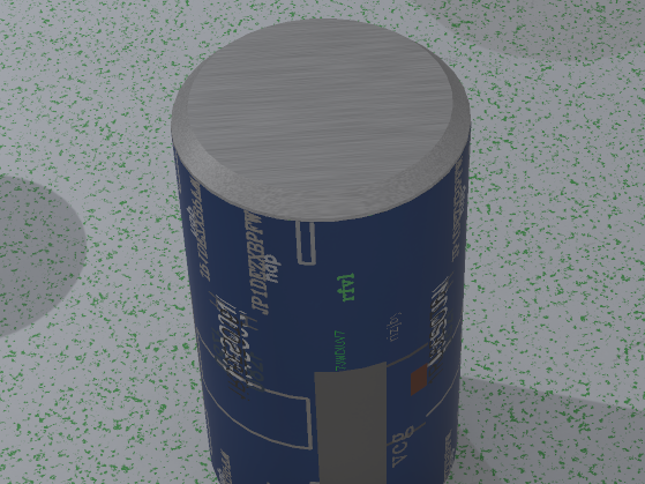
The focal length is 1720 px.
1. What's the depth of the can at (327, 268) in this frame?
about 37 cm
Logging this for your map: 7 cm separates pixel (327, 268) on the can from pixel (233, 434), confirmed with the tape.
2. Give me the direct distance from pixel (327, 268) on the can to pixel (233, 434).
7 cm
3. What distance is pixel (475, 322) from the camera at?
about 47 cm
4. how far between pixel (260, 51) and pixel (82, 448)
about 13 cm
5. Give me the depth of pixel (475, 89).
about 54 cm
